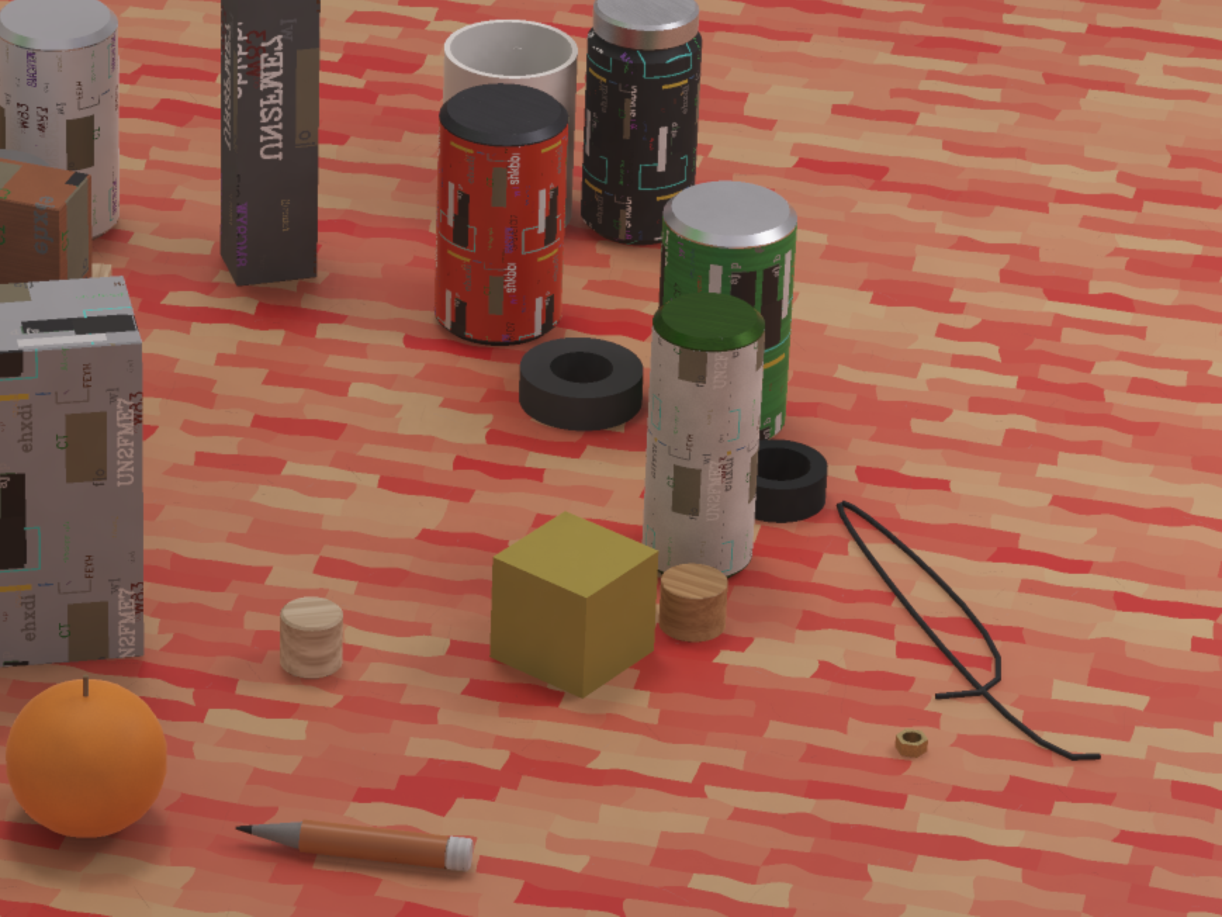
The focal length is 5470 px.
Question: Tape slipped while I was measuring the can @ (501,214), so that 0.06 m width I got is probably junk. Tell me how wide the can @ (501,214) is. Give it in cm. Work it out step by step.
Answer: Distance: about 278.7 cm
Edge pixels: (436, 212), (564, 216)
Size in pixels = sqrt((564 - 436)^2 + (216 - 212)^2) = 128 px
True size = distance * size in pixels / focal length = 278.7 * 128 / 5470 = 6.5 cm
